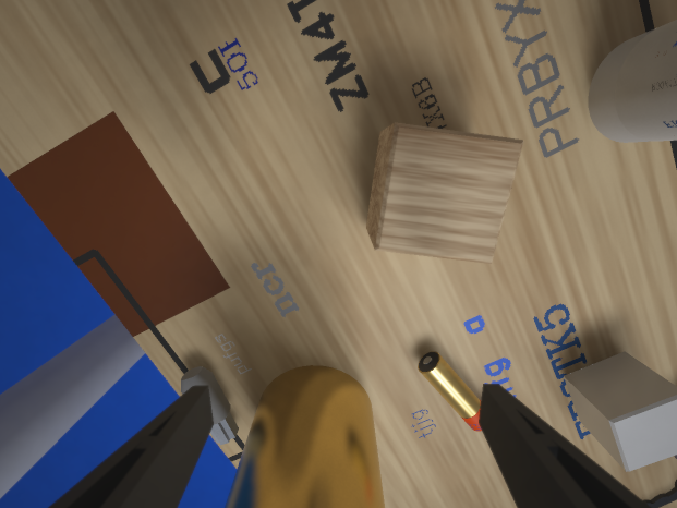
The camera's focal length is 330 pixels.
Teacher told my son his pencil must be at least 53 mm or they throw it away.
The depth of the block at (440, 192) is 114 mm.
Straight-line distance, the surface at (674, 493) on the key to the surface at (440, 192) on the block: 266 mm.
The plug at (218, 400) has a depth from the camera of 179 mm.
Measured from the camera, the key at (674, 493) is 207 mm away.
